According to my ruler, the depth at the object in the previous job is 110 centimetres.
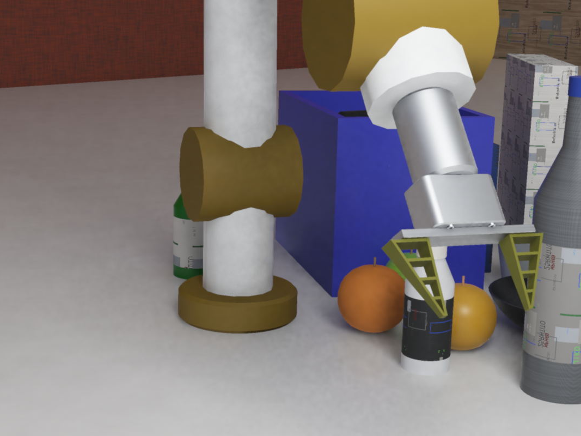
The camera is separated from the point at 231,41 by 117 centimetres.
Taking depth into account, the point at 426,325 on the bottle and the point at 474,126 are 35 centimetres apart.
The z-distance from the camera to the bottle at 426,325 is 108 centimetres.
